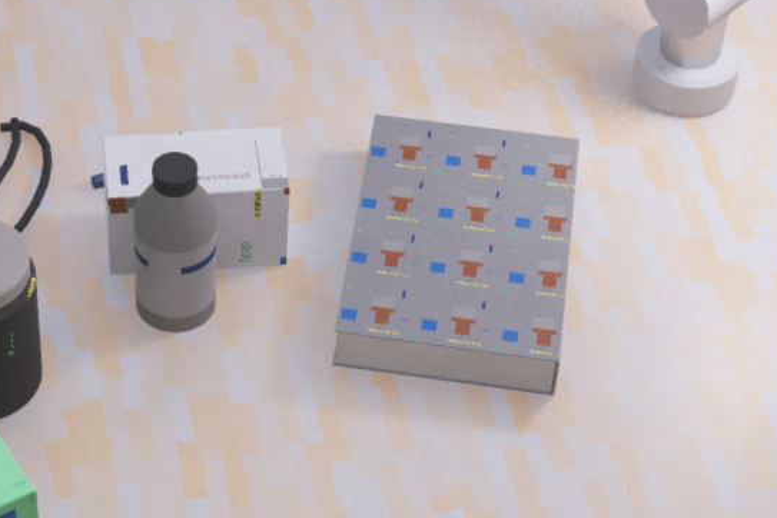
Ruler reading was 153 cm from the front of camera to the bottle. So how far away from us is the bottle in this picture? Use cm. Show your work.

Depth = 153.0 cm (from the question)
There's nothing to calculate: the depth is 153.0 cm.
